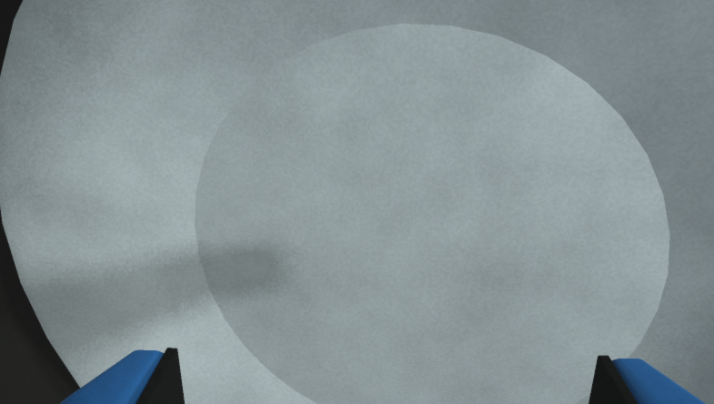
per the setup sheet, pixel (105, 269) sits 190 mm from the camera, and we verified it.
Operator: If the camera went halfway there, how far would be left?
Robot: 95 mm.
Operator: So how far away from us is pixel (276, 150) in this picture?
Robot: 170 mm.
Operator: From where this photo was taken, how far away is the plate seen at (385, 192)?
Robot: 169 mm.
